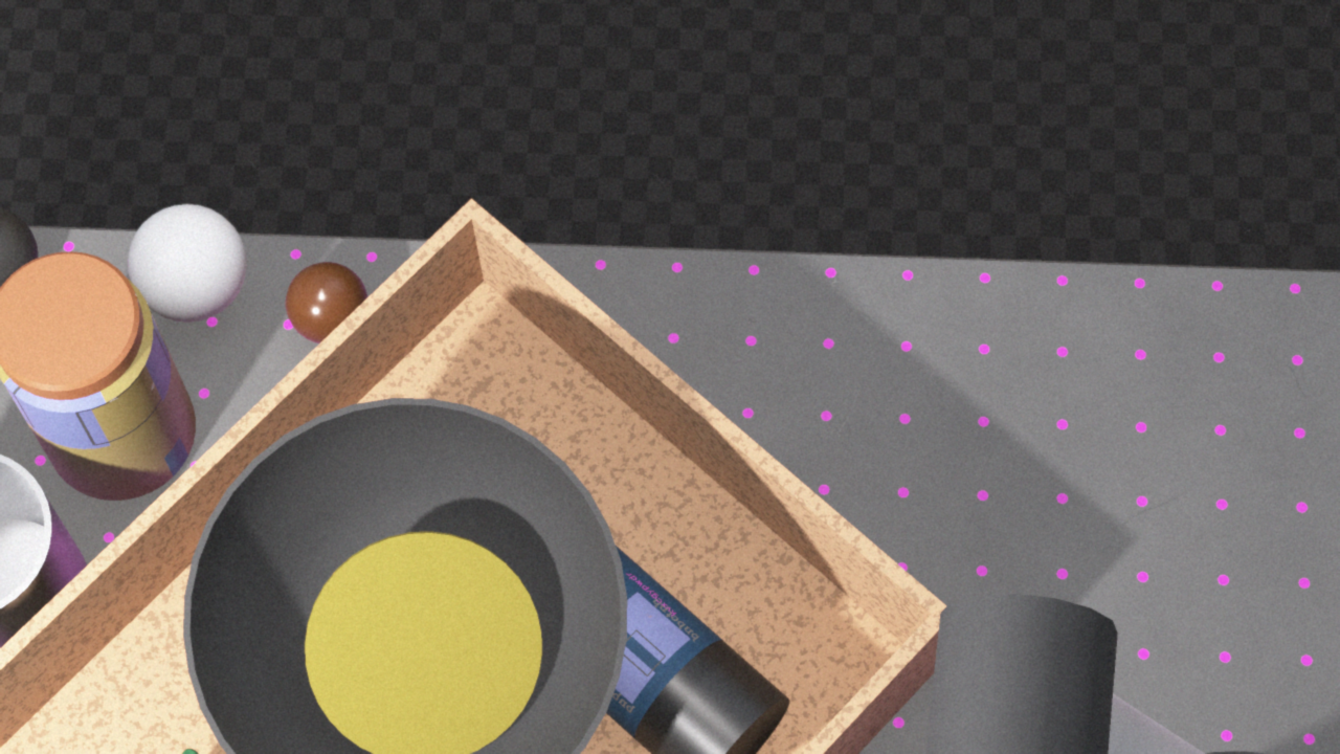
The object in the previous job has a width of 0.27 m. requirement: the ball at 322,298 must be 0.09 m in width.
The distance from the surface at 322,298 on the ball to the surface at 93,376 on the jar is 0.15 m.
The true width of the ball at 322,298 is 0.04 m.
